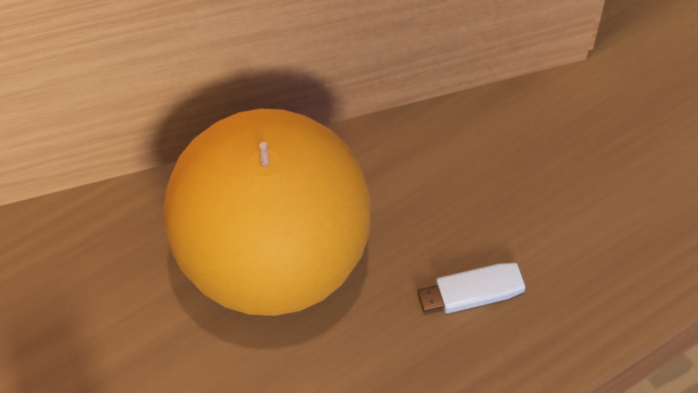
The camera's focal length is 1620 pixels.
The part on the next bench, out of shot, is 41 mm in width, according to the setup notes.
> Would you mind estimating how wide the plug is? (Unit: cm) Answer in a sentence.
In reality, the plug is 1.2 cm wide.
